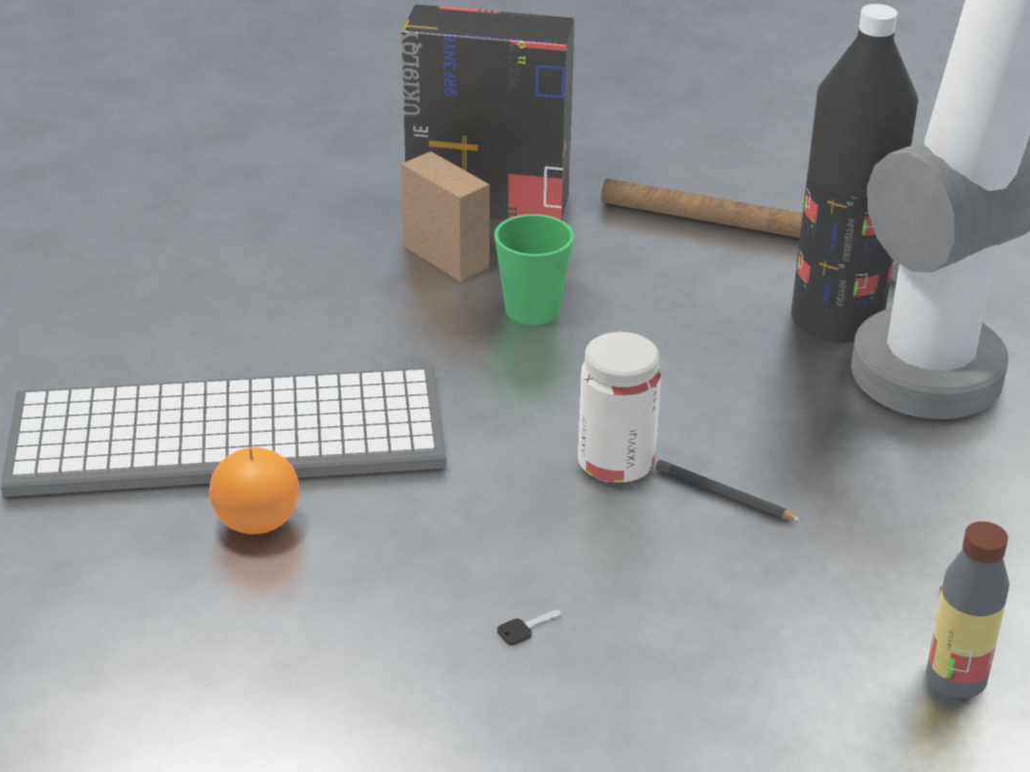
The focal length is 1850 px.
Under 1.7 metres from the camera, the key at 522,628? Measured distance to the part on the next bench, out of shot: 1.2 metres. yes
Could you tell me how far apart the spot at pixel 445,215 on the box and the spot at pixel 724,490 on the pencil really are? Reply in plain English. They're about 0.4 metres apart.
